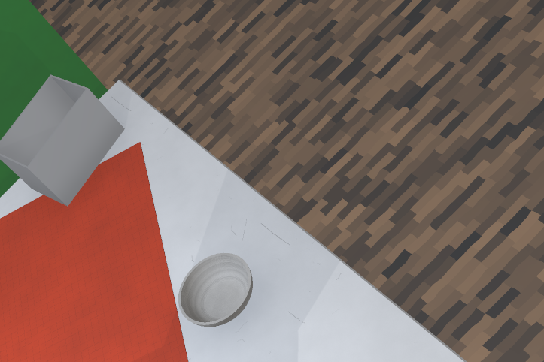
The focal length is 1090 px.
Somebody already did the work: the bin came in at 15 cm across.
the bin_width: 15 cm
